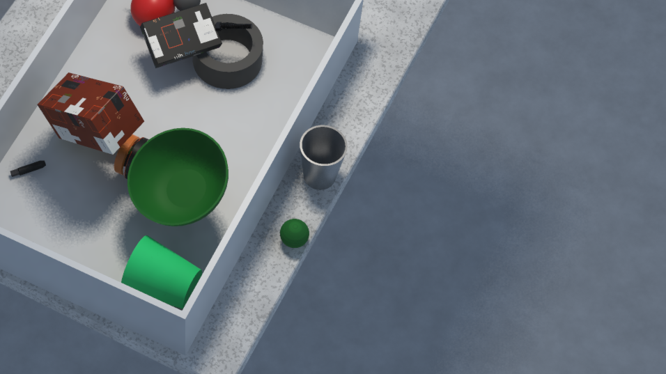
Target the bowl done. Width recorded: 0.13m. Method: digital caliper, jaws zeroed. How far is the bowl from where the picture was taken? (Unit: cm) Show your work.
Actual size = 13.0 cm (from the question)
Edges: (127, 176), (228, 176)
Size in pixels = 228 − 127 = 101 px
Focal length ≈ 1660 px
Distance from the camera = focal length × actual size ÷ size in pixels = 1660 × 13.0 ÷ 101 = 213.7 cm
